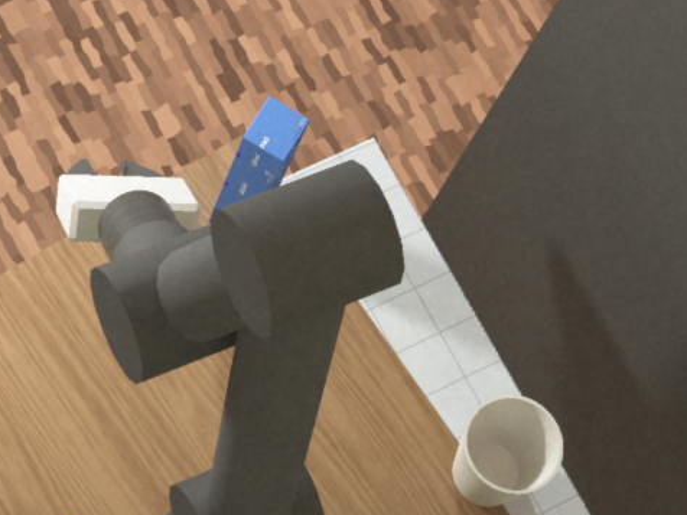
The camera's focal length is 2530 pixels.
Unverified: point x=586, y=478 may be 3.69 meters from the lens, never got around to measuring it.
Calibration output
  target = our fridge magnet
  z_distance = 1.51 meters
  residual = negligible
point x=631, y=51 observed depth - 2.19 meters
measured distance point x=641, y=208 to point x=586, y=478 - 0.46 meters
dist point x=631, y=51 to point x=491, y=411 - 0.33 meters
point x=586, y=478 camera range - 2.66 meters
